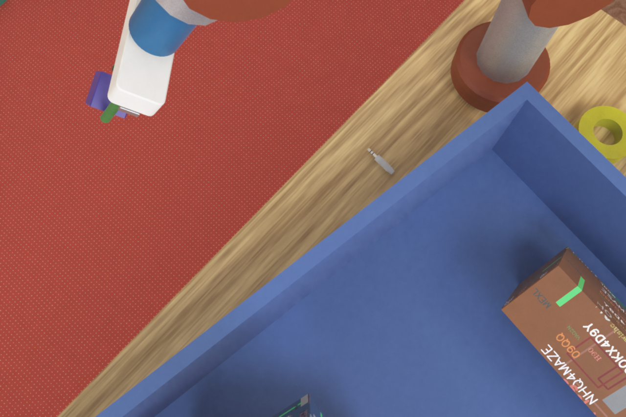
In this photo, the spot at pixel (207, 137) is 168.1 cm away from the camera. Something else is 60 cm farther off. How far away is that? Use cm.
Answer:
228.1 cm
